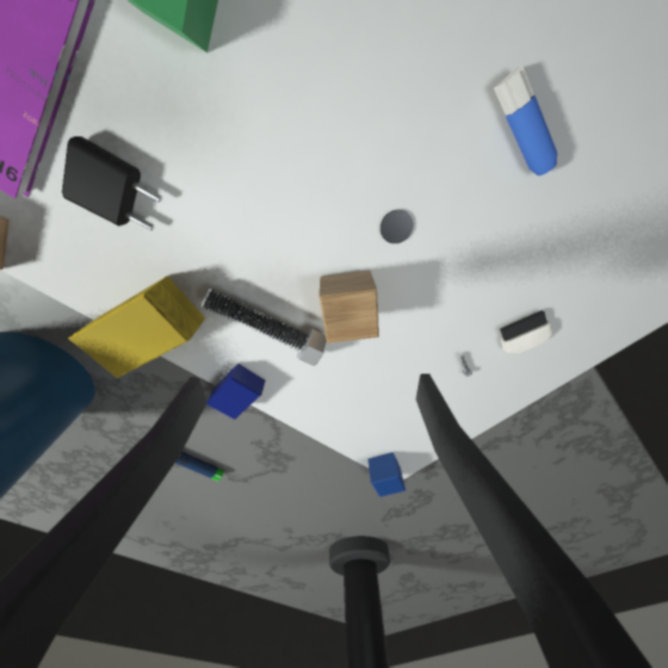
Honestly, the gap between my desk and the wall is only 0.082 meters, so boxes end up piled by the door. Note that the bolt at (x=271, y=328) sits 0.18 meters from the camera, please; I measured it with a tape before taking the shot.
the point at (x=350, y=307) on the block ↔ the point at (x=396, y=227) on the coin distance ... 0.053 meters.
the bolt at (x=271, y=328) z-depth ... 0.18 meters.
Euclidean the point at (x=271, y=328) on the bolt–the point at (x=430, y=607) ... 0.613 meters.
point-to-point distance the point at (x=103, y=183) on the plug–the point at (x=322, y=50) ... 0.117 meters.
